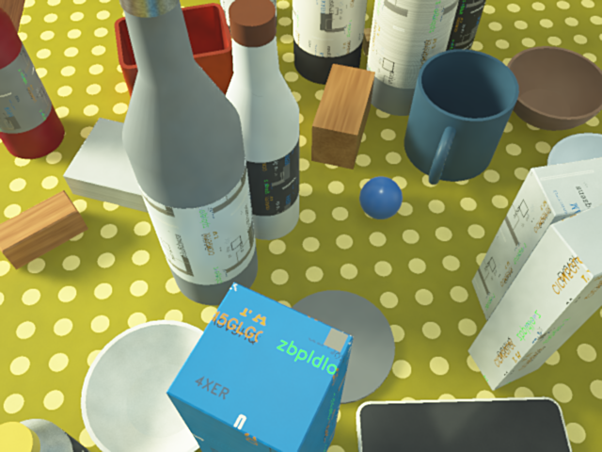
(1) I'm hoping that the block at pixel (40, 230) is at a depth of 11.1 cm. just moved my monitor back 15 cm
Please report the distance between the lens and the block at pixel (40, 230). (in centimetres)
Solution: 52.7 cm
